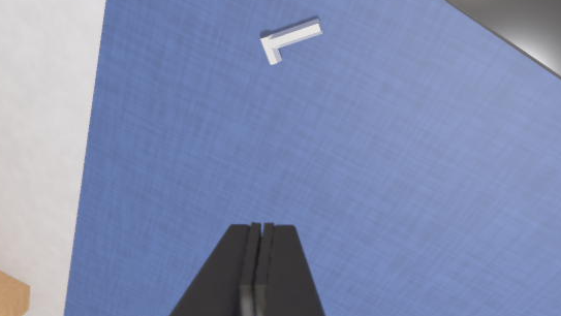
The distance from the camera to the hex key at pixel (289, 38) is 10.9 inches.
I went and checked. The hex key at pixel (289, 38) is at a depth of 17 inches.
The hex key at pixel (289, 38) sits 17 inches from the camera.
